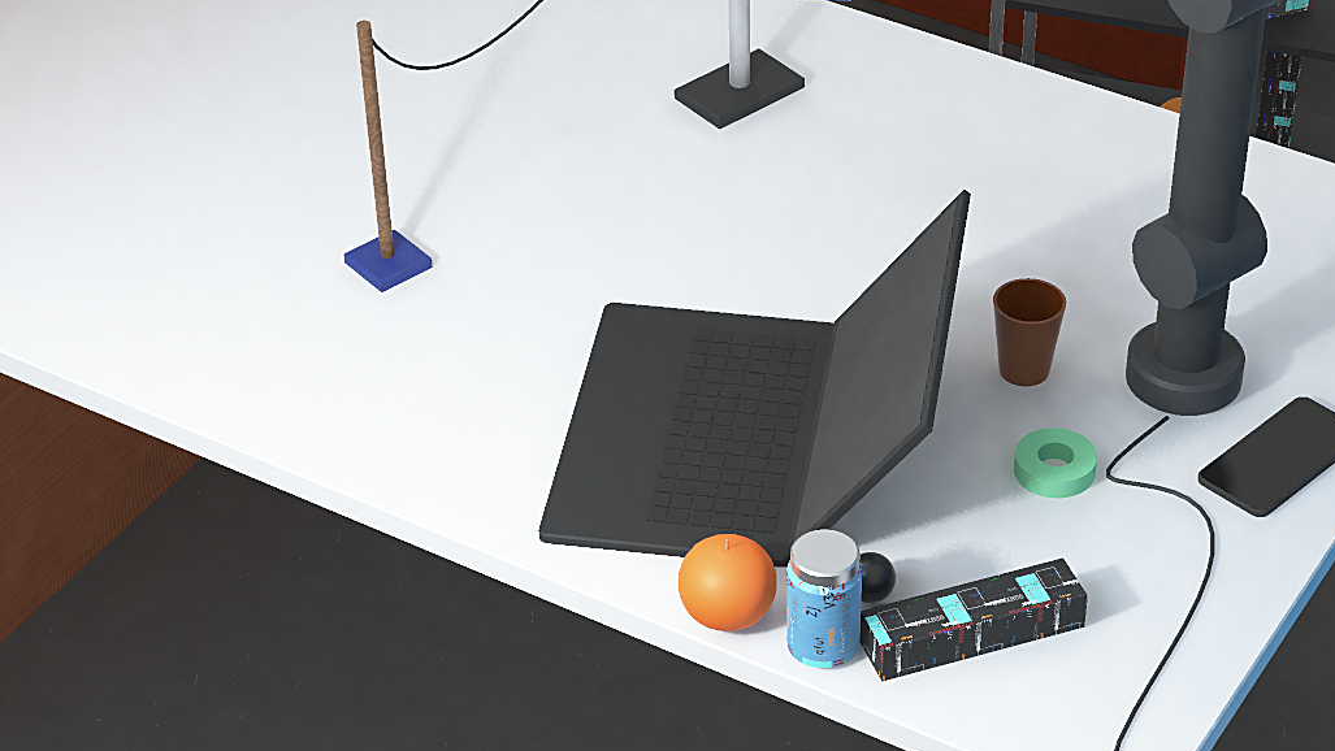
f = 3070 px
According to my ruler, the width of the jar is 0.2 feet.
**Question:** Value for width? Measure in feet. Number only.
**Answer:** 0.2

